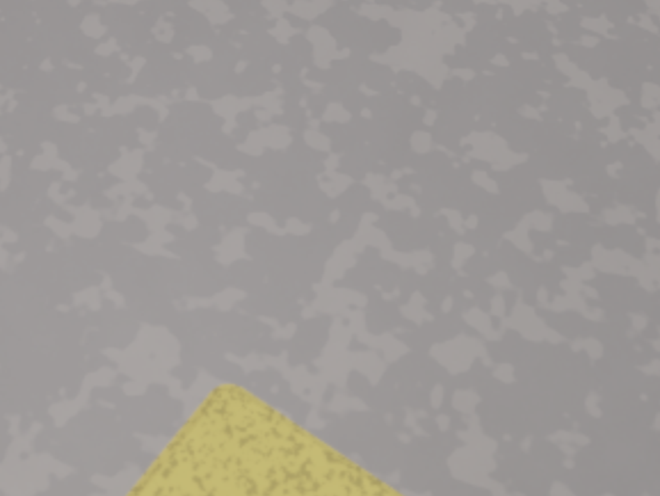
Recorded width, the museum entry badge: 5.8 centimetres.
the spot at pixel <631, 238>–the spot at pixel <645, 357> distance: 2.8 centimetres
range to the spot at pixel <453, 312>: 23 centimetres
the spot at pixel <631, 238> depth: 24.7 centimetres
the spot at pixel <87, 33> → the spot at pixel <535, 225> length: 10.8 centimetres
